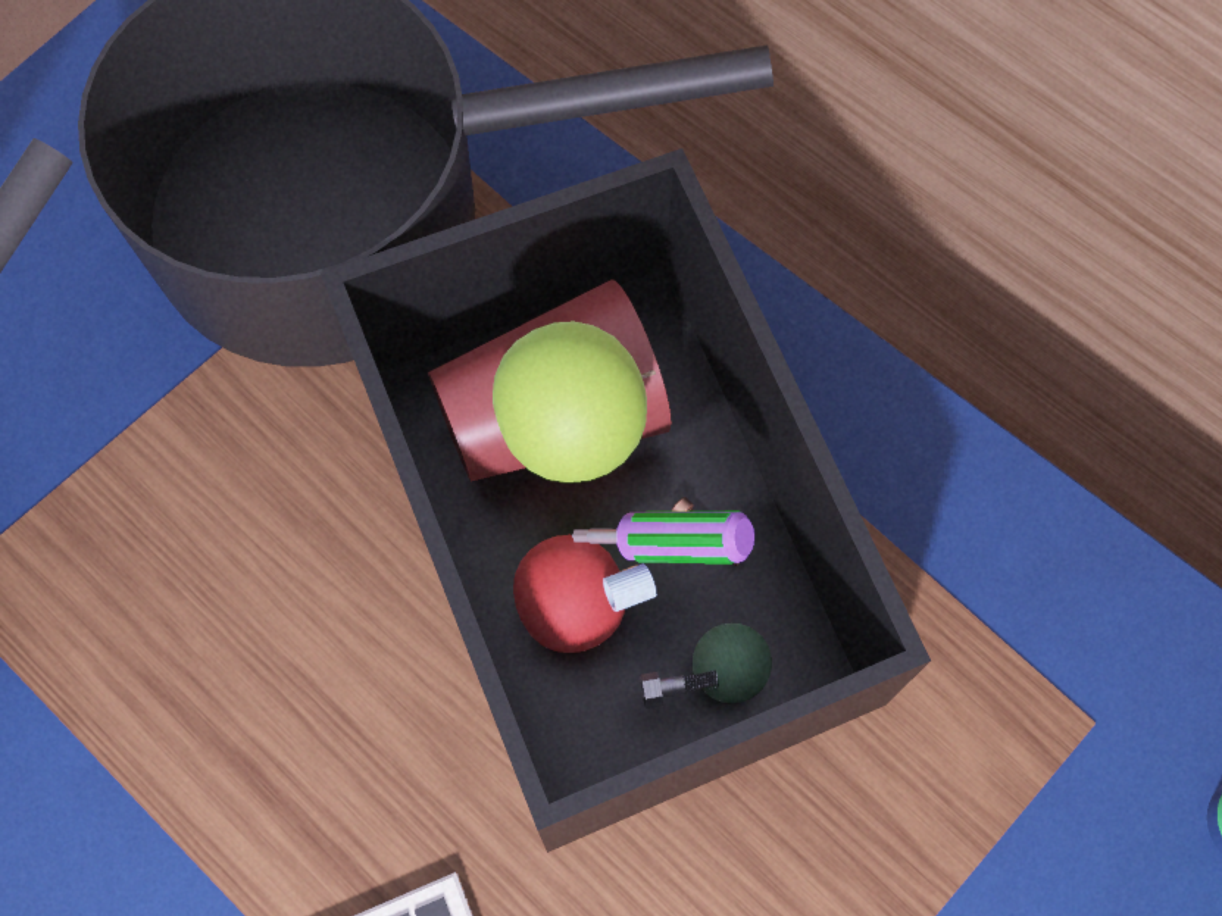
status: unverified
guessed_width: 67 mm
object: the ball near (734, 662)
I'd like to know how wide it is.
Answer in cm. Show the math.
Distance ≈ 77.1 cm
Opposite edges: (693, 663), (771, 663)
Size in pixels = 771 - 693 = 78 px
Focal length ≈ 1460 px
Physical size = distance * size in pixels / focal length = 77.1 * 78 / 1460 = 4.1 cm
